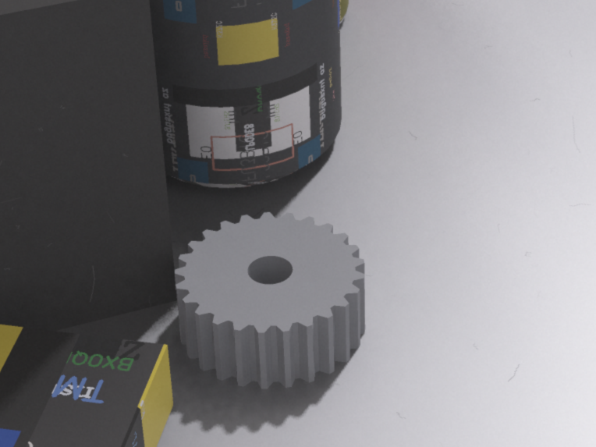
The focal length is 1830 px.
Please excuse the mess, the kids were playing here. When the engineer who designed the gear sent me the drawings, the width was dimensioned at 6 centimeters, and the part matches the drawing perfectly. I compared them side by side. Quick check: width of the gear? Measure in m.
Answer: 0.06
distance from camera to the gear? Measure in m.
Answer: 0.587
